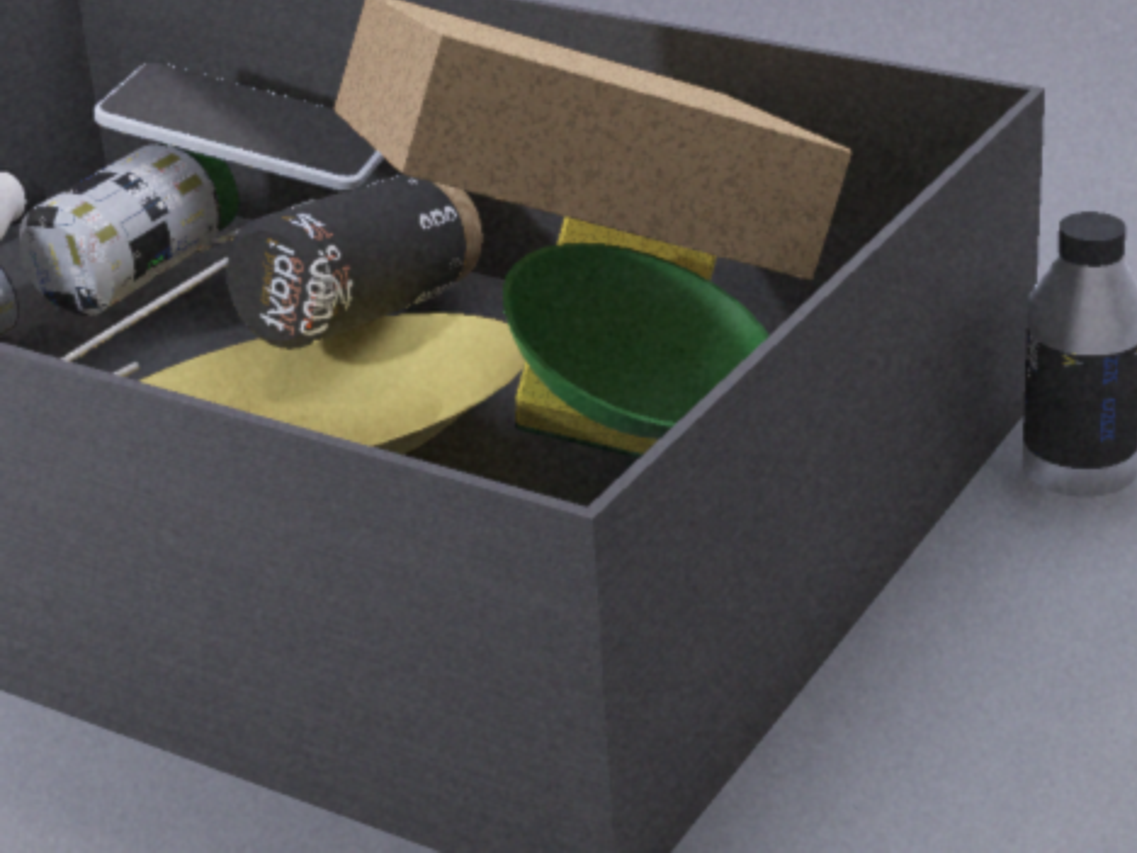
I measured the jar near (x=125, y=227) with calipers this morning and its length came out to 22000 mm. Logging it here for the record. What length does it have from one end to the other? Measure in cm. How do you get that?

22000 mm can't be right, so I'll go by the picture.
Distance: about 116.7 cm
Endpoints: (32, 279), (227, 168)
Size in the image = sqrt((227 - 32)^2 + (279 - 168)^2) = 224 px
Focal length: about 2250 px
Actual size = distance * size in the image / focal length = 116.7 * 224 / 2250 = 11.6 cm
